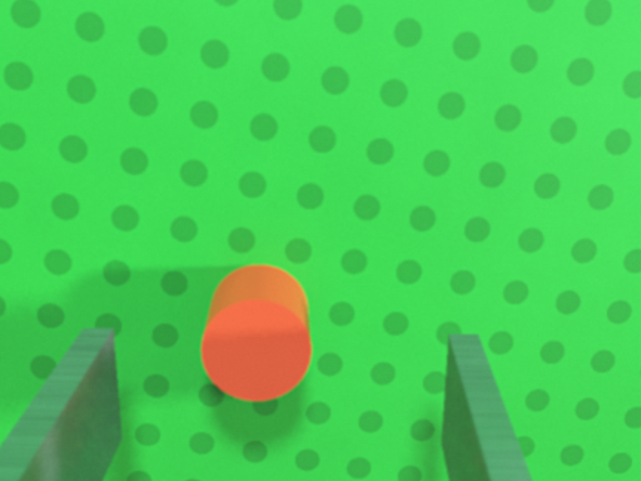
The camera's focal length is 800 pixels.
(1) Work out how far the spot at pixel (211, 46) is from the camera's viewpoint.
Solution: around 15.8 cm
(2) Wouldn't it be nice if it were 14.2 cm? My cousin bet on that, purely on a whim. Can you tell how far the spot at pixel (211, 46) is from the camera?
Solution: around 15.8 cm
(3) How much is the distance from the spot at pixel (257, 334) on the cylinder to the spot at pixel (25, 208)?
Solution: around 5.6 cm
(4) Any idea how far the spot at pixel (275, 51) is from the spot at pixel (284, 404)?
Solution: around 7.8 cm
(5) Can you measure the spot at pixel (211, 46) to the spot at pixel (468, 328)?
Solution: around 8.2 cm
